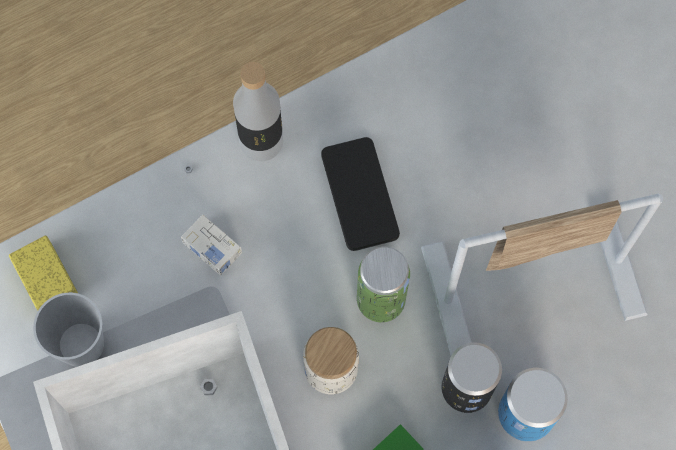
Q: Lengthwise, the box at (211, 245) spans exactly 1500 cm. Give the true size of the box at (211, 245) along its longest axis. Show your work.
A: 1500 cm can't be right, so I'll go by the picture.
Depth ≈ 194.3 cm
Endpoints: (191, 227), (232, 262)
Apparent size = √((232 − 191)² + (262 − 227)²) = 54 px
Focal length ≈ 1470 px
True size = depth × apparent size ÷ focal length = 194.3 × 54 ÷ 1470 = 7.1 cm
